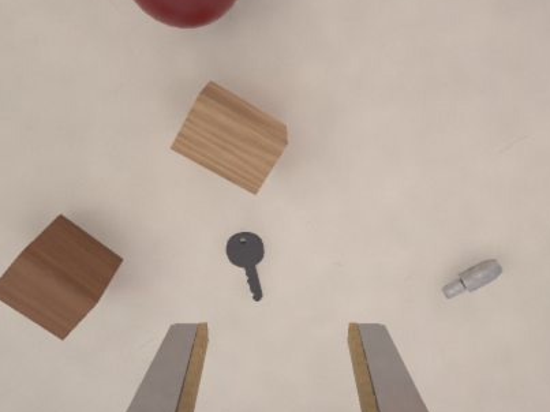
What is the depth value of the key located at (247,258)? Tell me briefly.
Roughly 303mm.
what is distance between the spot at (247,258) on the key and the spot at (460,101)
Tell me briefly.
156mm
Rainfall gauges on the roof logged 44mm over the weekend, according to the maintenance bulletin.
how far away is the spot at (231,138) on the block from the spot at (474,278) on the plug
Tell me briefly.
Roughly 176mm.
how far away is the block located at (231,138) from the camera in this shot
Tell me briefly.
Depth: 236mm.
